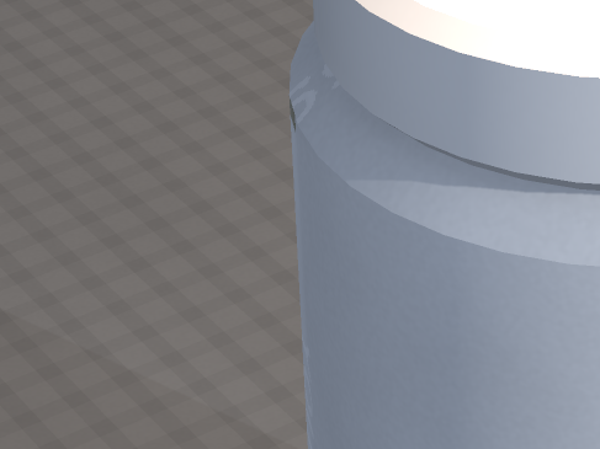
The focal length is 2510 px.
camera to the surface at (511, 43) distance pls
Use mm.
~223 millimetres

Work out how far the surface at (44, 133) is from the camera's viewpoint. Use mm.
~461 millimetres

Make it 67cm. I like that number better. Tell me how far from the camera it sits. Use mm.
~461 millimetres

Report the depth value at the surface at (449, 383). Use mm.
~242 millimetres

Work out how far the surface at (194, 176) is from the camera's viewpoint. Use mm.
~447 millimetres

